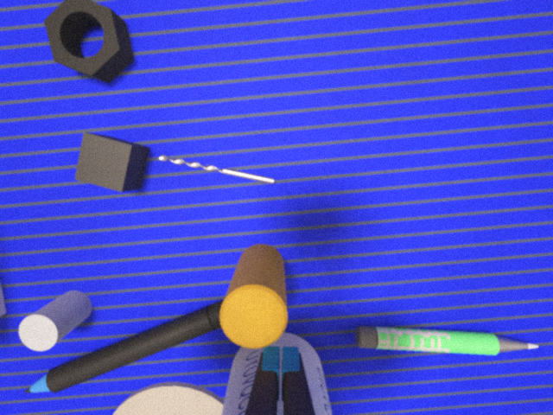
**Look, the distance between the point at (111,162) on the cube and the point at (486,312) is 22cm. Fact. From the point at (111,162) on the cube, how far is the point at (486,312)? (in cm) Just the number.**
22

